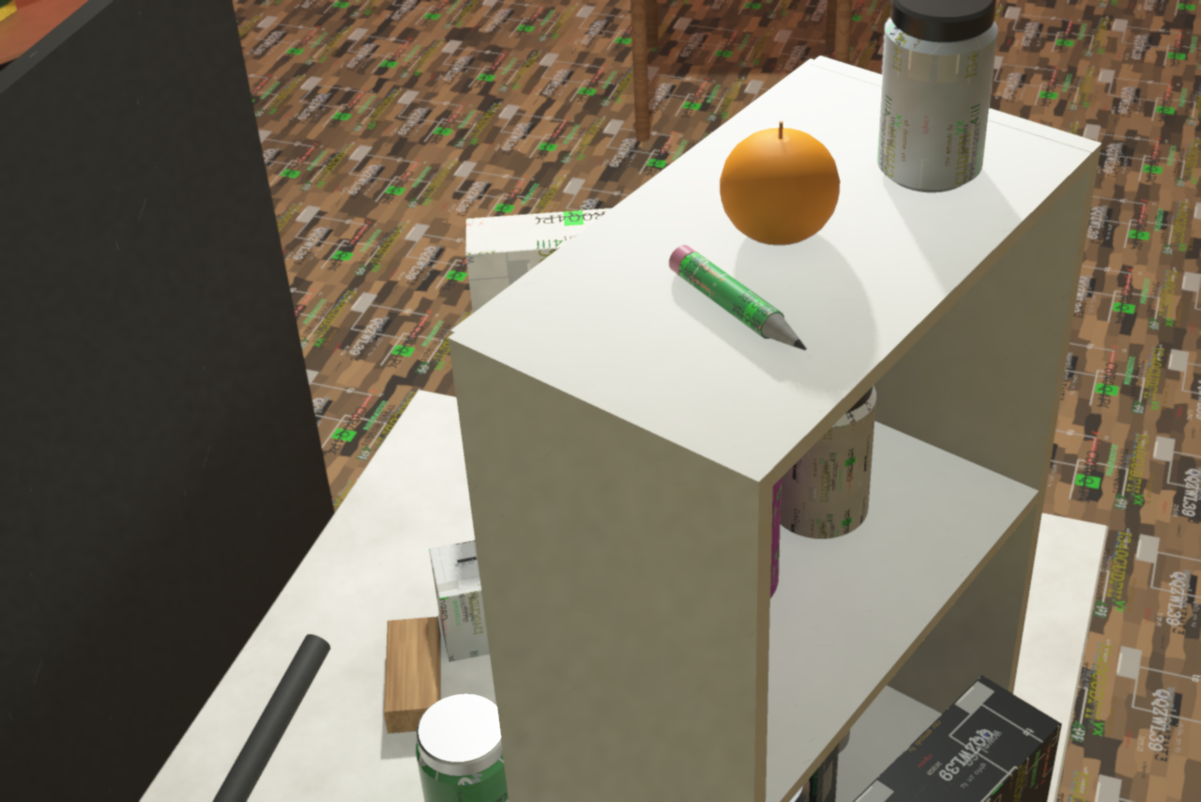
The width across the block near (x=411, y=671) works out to 45 mm.
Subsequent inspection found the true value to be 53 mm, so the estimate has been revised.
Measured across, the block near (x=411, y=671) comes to 53 mm.
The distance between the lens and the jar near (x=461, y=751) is 1401 mm.
